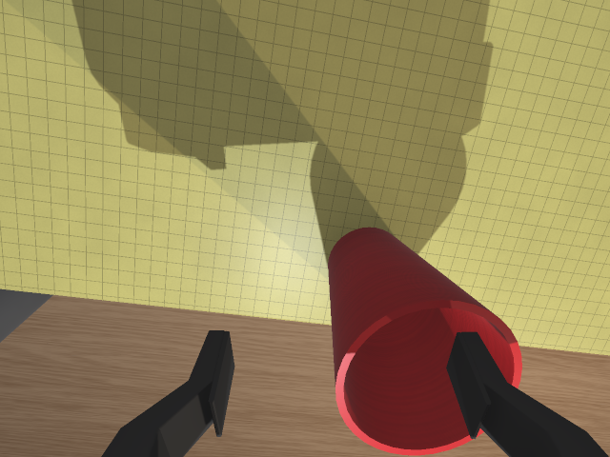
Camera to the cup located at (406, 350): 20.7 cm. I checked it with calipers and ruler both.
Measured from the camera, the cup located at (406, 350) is 20.7 cm away.
